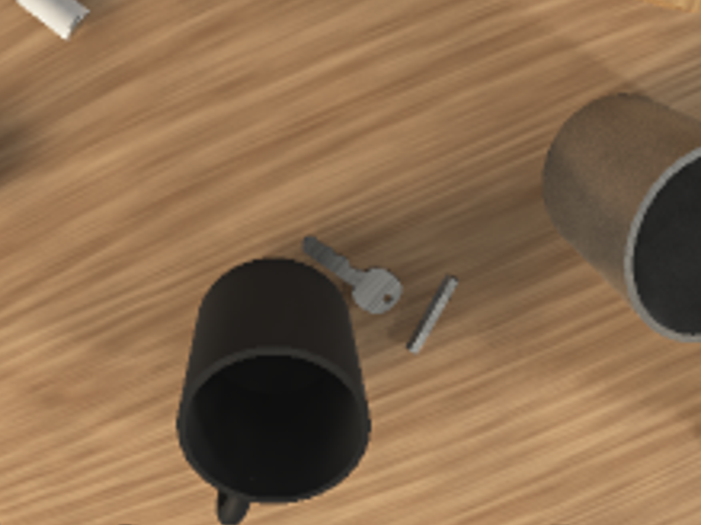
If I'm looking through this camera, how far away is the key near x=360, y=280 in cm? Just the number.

31

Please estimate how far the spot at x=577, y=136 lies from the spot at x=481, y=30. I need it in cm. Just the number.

6

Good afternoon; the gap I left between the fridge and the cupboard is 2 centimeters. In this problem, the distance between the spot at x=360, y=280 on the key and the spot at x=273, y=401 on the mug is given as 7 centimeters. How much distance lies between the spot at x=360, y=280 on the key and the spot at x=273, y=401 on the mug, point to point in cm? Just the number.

7

